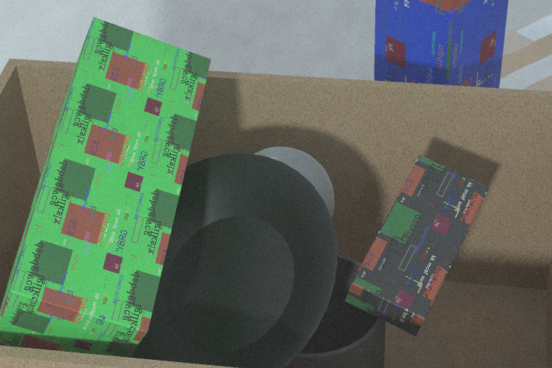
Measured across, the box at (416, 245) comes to 0.046 meters.
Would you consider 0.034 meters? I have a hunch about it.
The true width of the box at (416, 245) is 0.046 meters.
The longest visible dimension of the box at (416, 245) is 0.102 meters.
